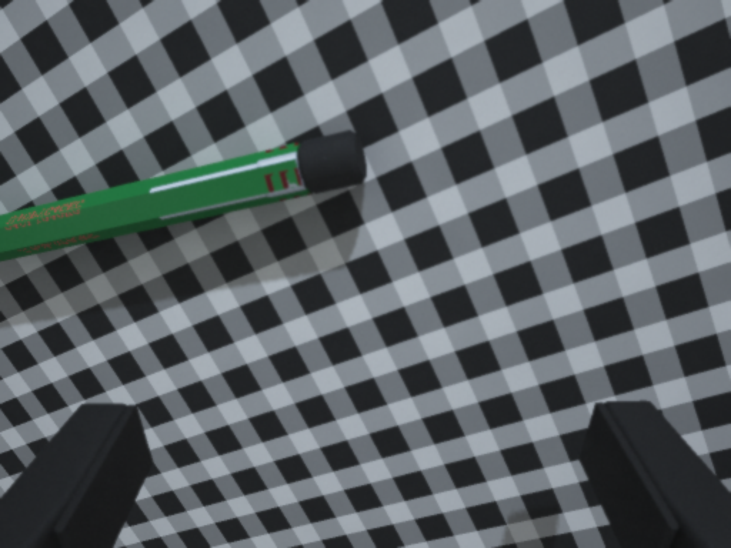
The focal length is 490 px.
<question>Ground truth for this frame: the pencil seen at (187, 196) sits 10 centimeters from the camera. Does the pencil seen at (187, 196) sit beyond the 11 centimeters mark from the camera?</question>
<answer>Nope.</answer>
